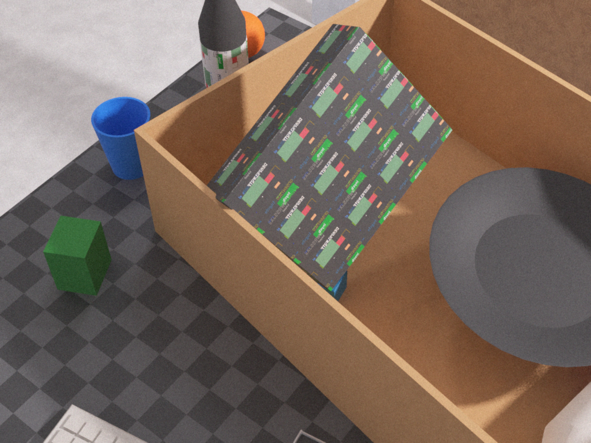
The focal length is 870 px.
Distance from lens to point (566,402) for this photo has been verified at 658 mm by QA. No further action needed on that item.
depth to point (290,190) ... 643 mm
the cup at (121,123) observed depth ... 811 mm
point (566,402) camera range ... 658 mm
